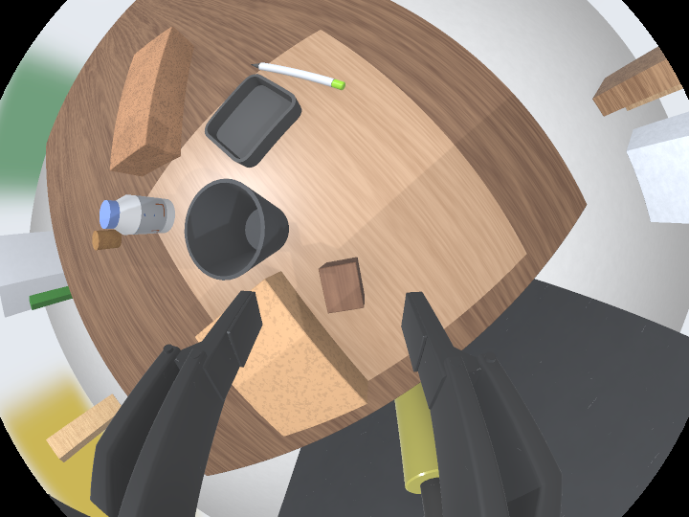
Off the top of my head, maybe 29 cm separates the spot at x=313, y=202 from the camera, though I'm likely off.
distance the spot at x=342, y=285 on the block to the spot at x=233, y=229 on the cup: 12 cm.
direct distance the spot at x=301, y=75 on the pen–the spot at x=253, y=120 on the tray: 7 cm.
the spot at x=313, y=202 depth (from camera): 23 cm.
